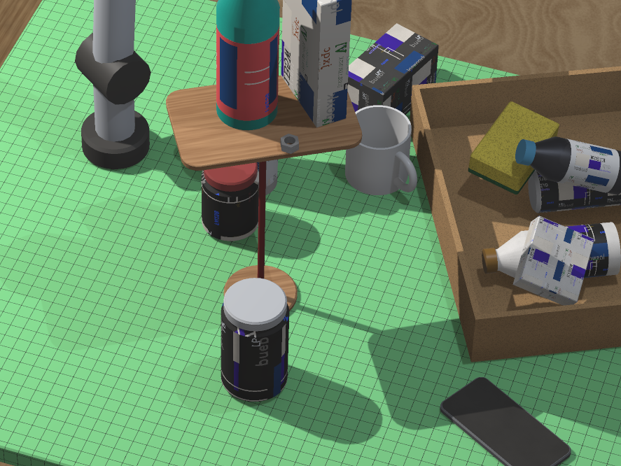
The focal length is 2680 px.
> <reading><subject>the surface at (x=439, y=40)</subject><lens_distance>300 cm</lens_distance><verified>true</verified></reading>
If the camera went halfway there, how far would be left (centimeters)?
150 cm
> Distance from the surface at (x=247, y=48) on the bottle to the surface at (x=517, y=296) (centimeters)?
40 cm
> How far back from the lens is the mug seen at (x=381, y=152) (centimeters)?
249 cm
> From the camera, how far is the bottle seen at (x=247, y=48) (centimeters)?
219 cm
